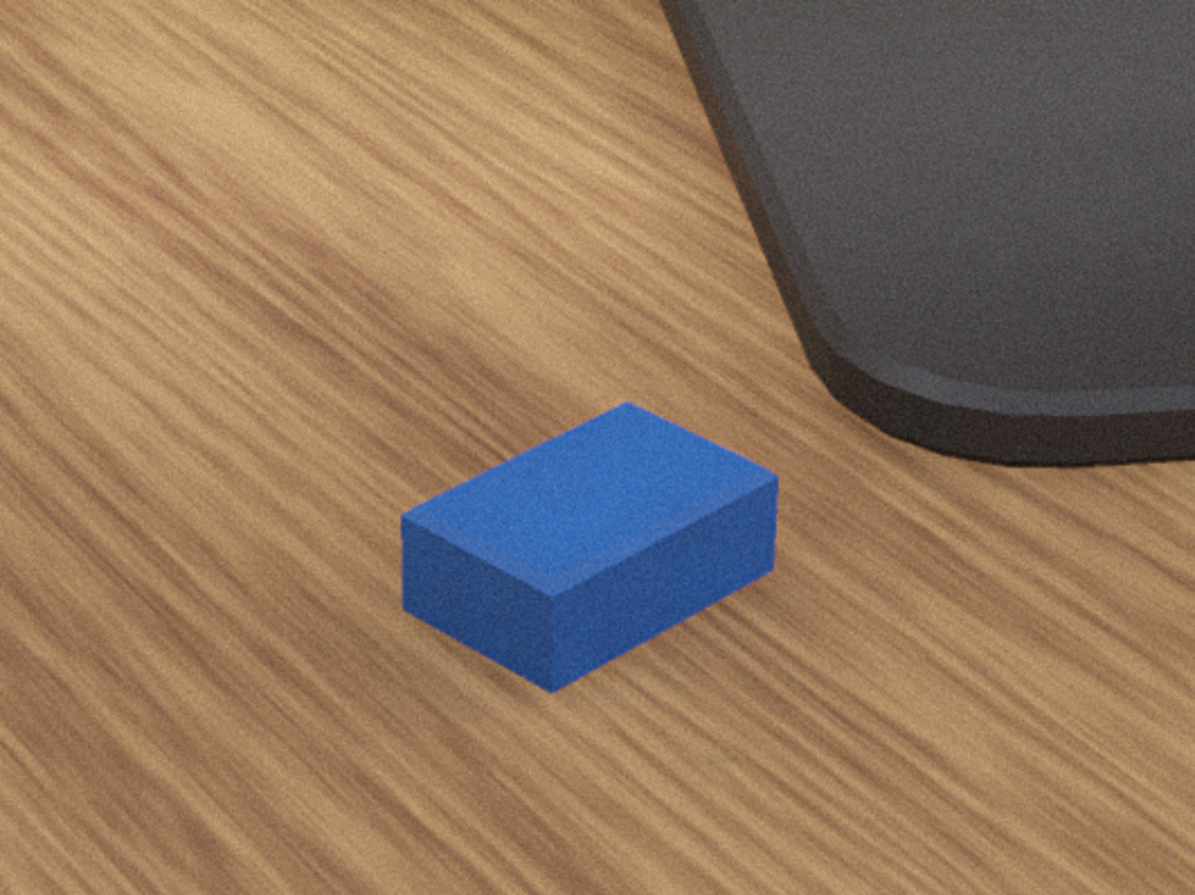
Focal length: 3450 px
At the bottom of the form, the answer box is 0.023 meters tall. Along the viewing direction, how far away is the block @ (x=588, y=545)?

0.352 meters

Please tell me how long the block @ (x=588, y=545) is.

0.038 meters

